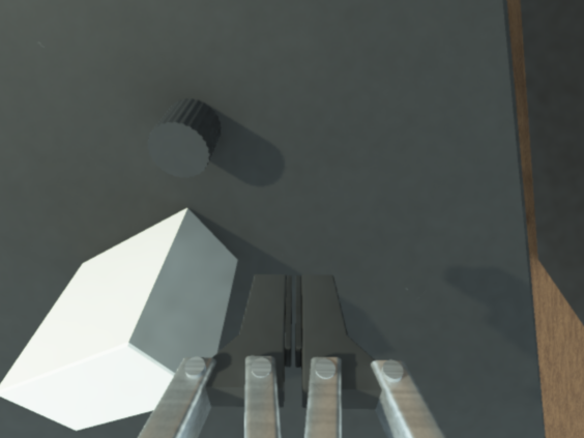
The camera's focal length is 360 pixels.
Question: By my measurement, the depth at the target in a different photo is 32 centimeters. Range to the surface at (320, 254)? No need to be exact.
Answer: 20 centimeters

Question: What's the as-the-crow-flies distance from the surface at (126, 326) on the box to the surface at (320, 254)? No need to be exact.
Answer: 10 centimeters

